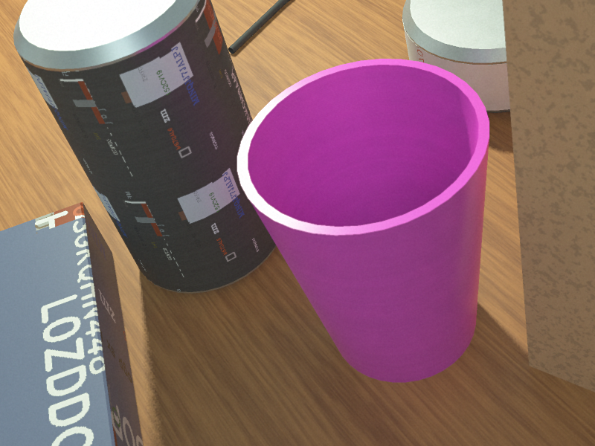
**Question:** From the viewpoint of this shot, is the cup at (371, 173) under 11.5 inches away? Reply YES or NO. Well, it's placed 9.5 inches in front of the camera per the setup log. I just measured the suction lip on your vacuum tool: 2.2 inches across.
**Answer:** YES

